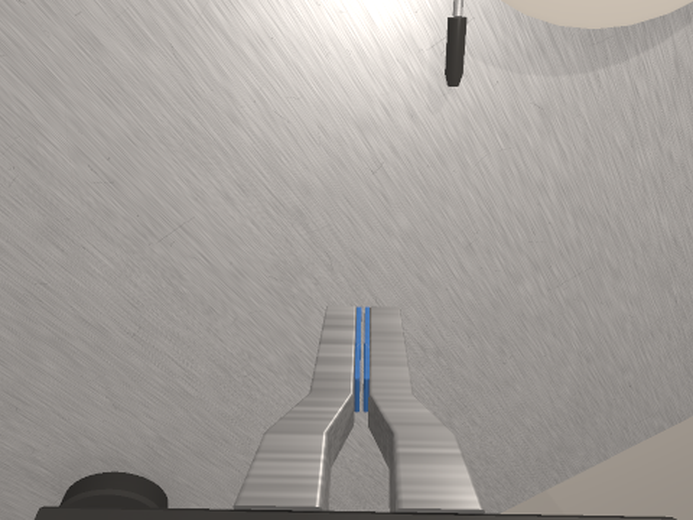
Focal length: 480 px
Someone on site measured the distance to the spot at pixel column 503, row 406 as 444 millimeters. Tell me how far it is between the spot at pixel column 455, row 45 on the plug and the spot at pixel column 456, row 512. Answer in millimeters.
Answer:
260 millimeters.
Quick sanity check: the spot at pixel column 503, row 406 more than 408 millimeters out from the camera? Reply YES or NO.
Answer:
YES.
